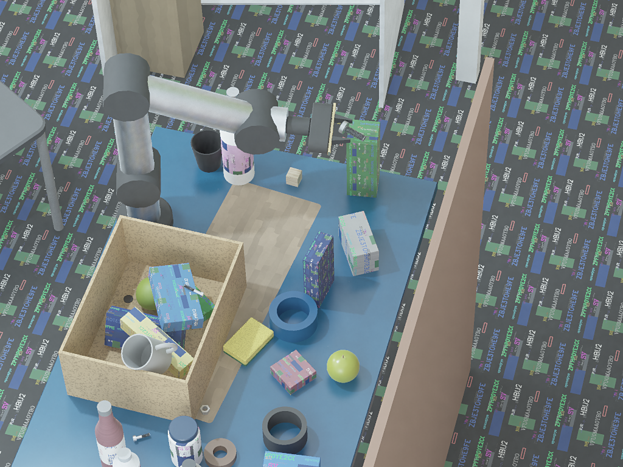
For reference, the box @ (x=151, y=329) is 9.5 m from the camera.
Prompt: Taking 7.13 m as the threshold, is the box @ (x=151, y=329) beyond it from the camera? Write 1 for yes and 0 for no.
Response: 1

